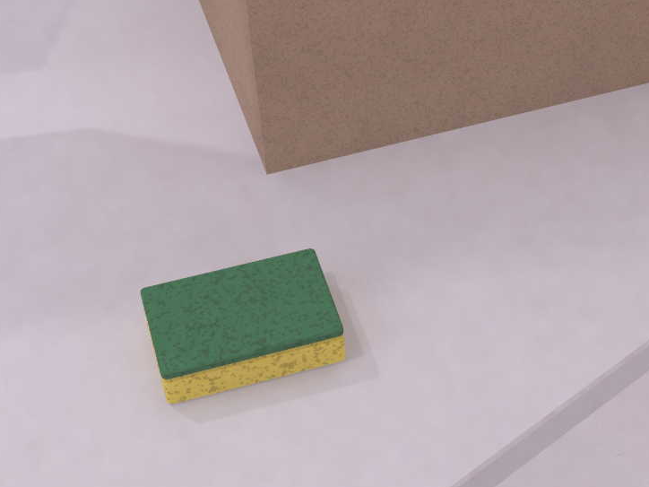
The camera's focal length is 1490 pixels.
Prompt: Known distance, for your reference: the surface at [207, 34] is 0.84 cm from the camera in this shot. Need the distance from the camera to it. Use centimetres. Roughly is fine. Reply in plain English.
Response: I think there's been a mix-up: it looks like 106 cm, not 0.84 cm.

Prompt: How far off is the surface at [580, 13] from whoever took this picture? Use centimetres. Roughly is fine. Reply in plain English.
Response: Depth: 94 cm.

